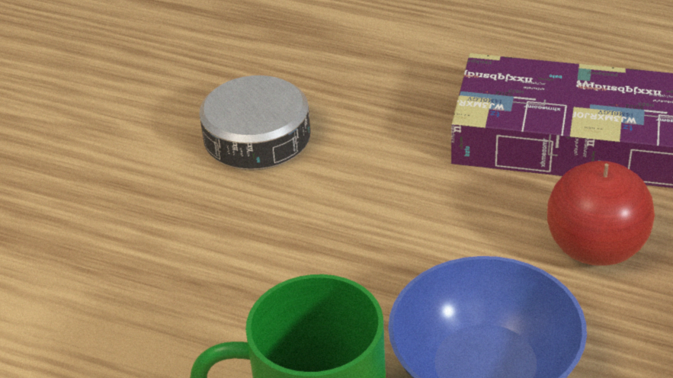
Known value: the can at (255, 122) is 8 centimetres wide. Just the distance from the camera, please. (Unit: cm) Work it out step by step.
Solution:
Actual size ≈ 8.0 cm (given)
Edges: (202, 130), (308, 115)
Size in pixels = √((308 − 202)² + (130 − 115)²) = 107 px
Focal length ≈ 1200 px
Distance from the camera = focal length × actual size / size in pixels = 1200 × 8.0 / 107 = 89.7 cm
